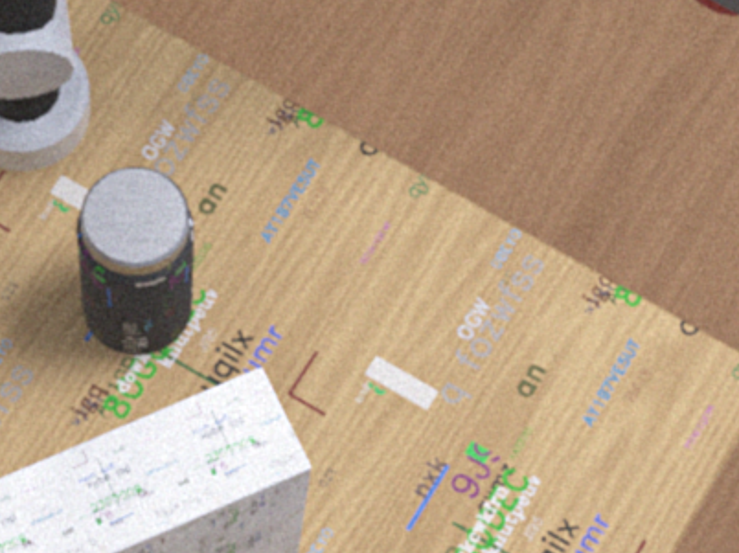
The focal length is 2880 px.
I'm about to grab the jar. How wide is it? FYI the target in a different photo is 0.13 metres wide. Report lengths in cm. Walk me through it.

Depth ≈ 155.8 cm
Opposite edges: (79, 260), (192, 260)
Size in pixels = 192 − 79 = 113 px
Physical size = depth × size in pixels / focal length = 155.8 × 113 / 2880 = 6.1 cm
